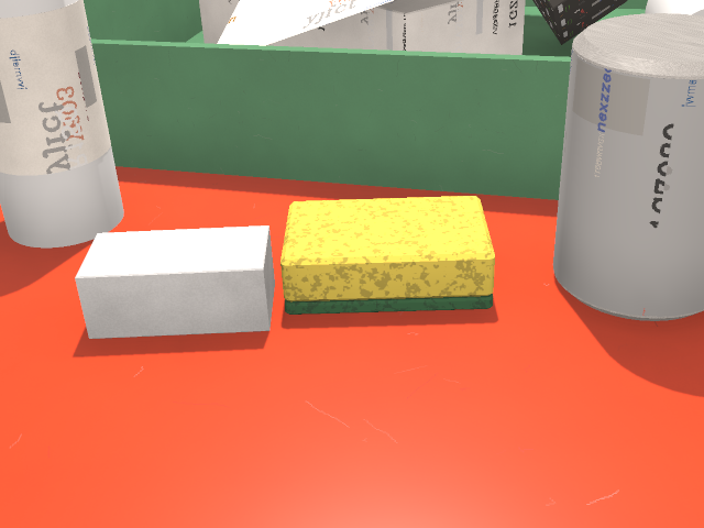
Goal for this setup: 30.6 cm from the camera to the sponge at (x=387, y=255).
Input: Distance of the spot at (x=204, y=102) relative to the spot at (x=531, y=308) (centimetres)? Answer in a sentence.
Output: The distance is about 22.5 cm.
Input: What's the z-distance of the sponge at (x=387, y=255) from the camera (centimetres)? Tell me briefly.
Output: Roughly 36.3 cm.
